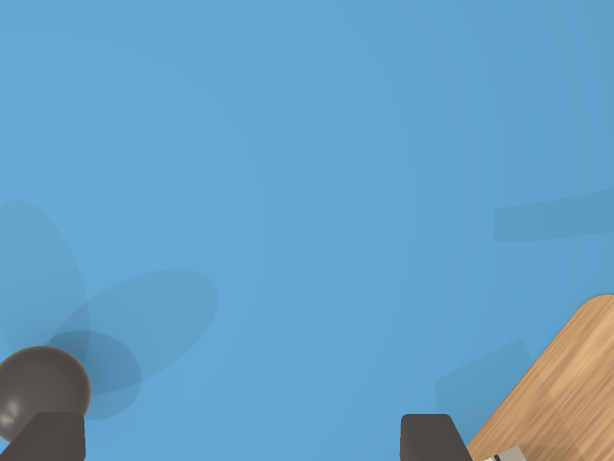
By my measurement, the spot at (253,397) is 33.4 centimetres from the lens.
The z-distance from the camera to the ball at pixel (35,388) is 28.9 centimetres.
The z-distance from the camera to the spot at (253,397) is 33.4 centimetres.
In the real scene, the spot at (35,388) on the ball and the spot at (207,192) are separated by 11.6 centimetres, point to point.
